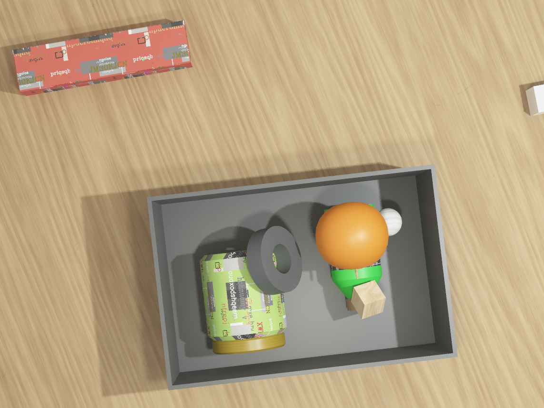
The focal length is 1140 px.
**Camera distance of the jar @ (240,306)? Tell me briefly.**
Estimated at 1201 millimeters.

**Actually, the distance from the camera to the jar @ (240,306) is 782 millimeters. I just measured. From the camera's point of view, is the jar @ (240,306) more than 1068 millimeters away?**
No.

